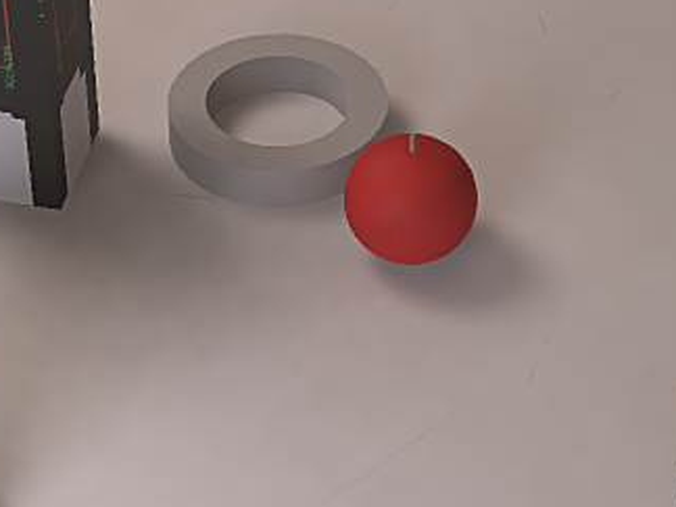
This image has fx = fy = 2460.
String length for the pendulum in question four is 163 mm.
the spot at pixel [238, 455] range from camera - 1124 mm
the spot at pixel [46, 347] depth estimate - 1177 mm
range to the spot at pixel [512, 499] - 1105 mm
